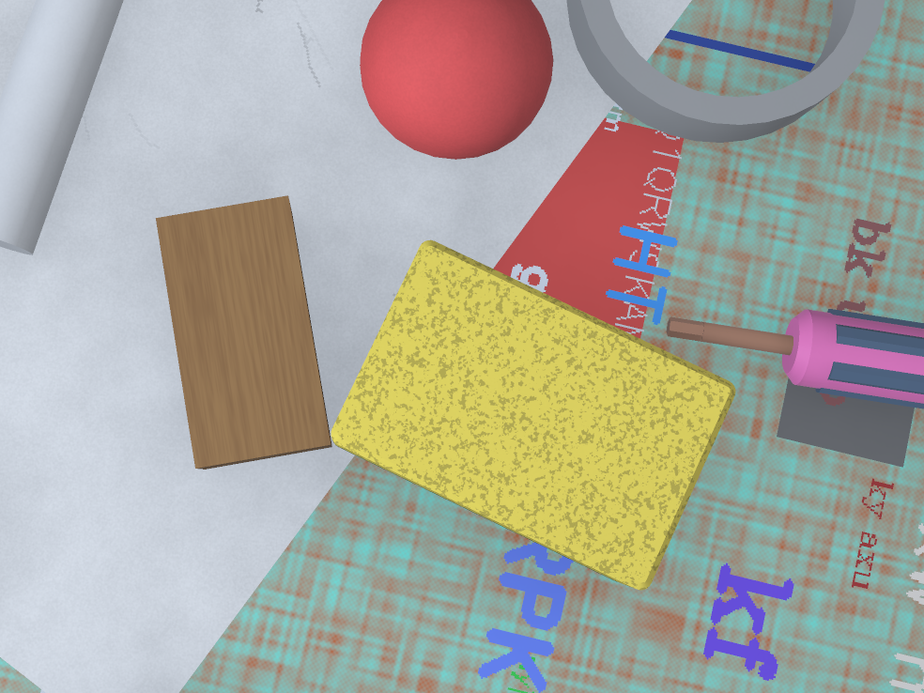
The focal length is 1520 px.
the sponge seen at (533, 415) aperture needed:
0.06 m
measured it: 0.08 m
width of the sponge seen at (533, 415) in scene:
0.08 m
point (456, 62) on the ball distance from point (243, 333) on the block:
0.12 m
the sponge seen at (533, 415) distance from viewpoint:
0.54 m
